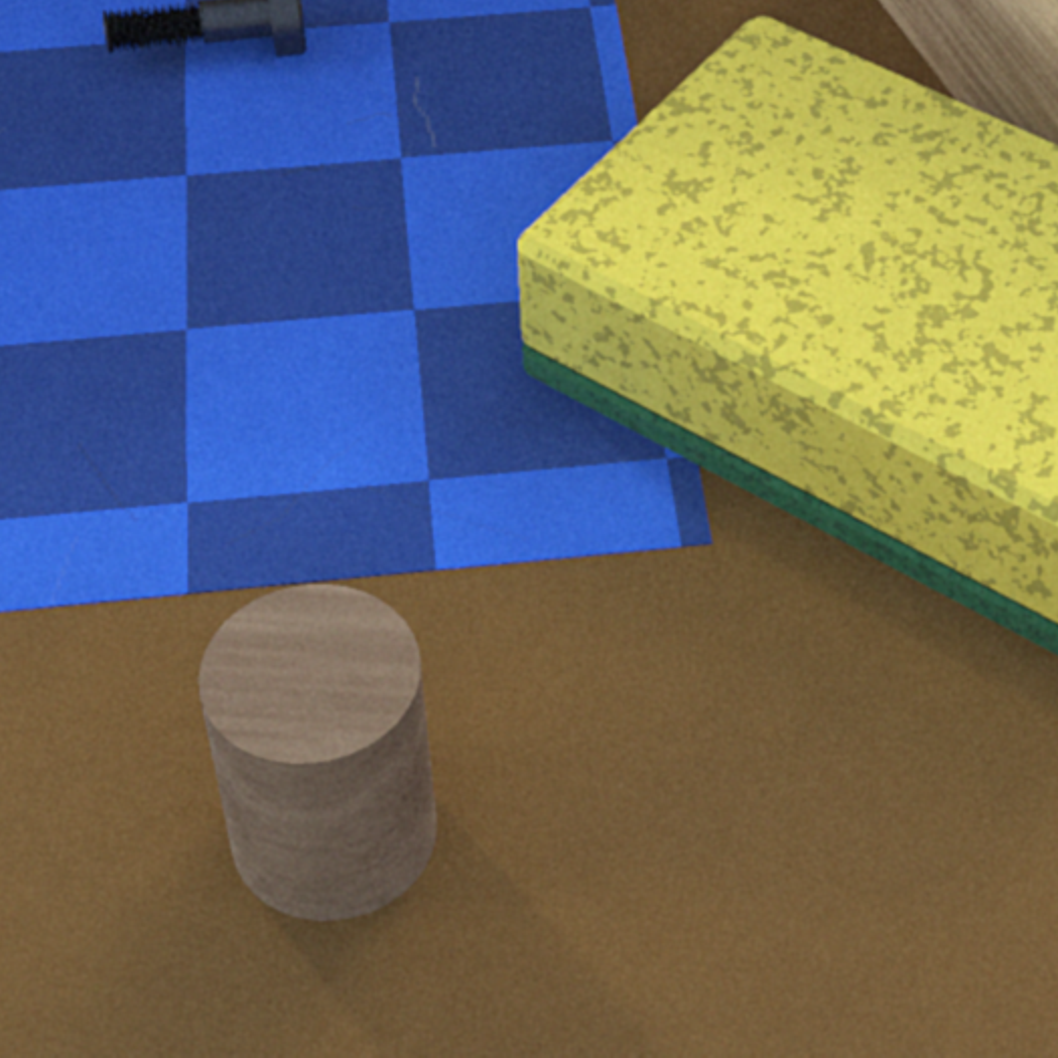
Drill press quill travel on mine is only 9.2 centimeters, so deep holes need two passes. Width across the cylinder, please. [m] 0.026
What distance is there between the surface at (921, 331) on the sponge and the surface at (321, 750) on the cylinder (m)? 0.112
